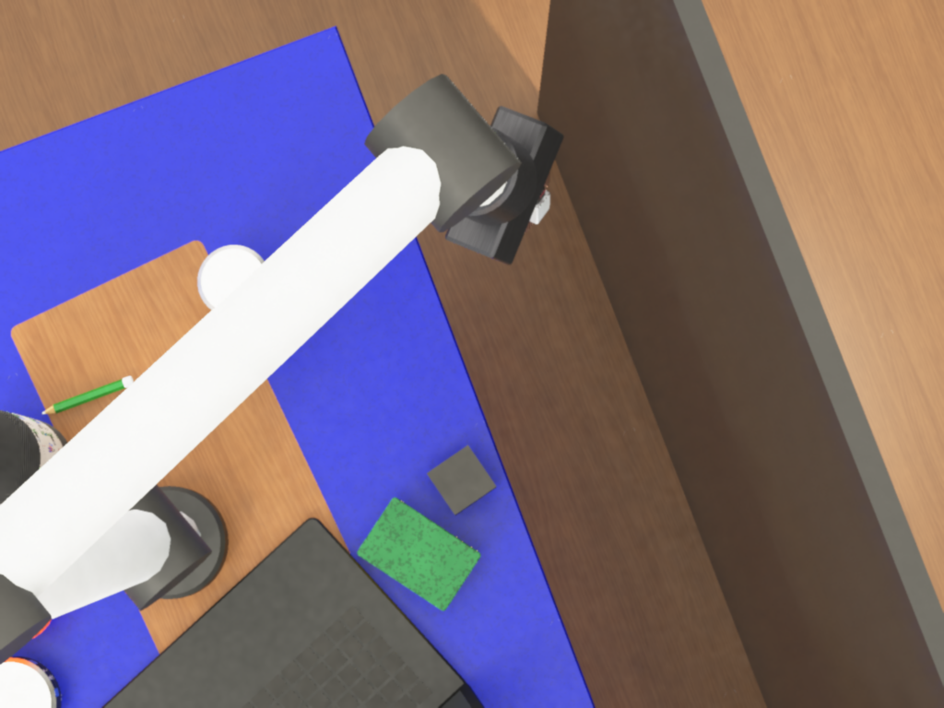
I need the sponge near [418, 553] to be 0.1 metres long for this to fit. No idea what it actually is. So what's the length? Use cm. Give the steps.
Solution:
Depth ~ 206.3 cm
Edge pixels: (374, 524), (463, 583)
Size in pixels = sqrt((463 - 374)**2 + (583 - 524)**2) = 107 px
Focal length ~ 2210 px
Actual size = depth * size in pixels / focal length = 206.3 * 107 / 2210 = 10.0 cm
